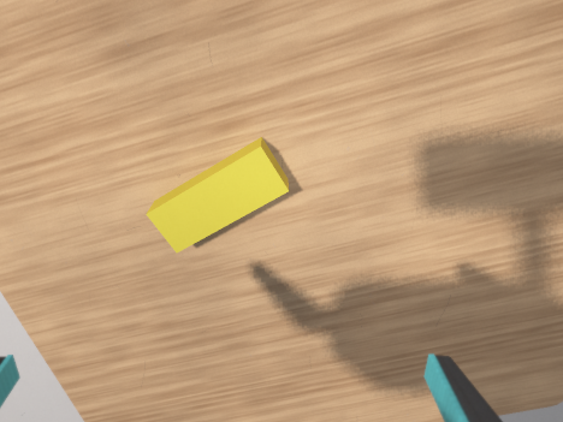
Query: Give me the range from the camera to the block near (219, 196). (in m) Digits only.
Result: 0.207
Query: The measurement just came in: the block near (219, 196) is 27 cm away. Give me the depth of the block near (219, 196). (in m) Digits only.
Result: 0.27
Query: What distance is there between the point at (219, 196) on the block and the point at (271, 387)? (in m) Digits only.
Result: 0.188
